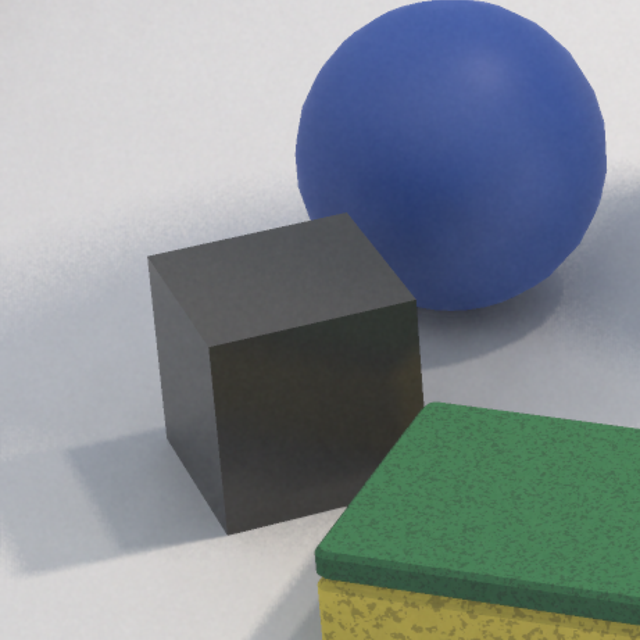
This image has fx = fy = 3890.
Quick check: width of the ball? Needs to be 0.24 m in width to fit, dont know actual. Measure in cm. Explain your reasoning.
Distance ≈ 82.3 cm
Edge pixels: (337, 50), (577, 246)
Span in pixels = √((577 - 337)² + (246 - 50)²) = 310 px
True span = distance × span in pixels / focal length = 82.3 × 310 / 3890 = 6.6 cm
